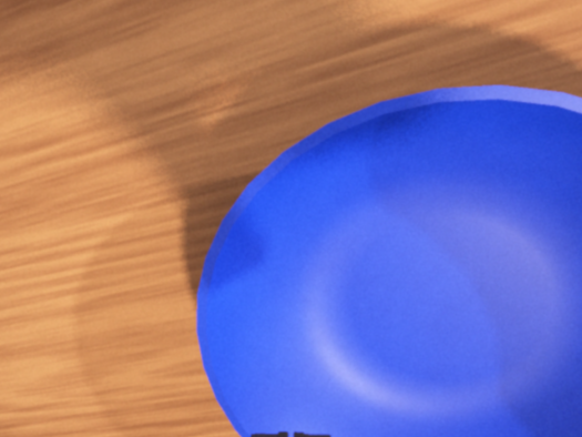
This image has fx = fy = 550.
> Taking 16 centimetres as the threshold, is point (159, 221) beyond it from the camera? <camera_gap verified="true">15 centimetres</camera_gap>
no
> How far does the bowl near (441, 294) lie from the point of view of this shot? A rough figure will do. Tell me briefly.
It's 14 centimetres away.
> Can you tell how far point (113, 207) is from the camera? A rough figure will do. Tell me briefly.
It's 15 centimetres away.
